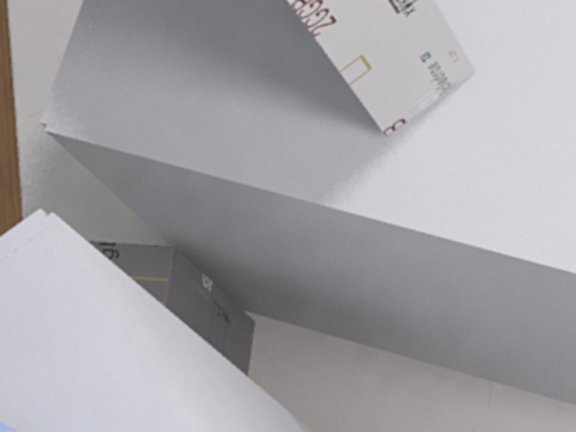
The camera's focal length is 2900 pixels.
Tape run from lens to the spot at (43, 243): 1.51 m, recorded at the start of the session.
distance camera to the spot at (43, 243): 1.51 m
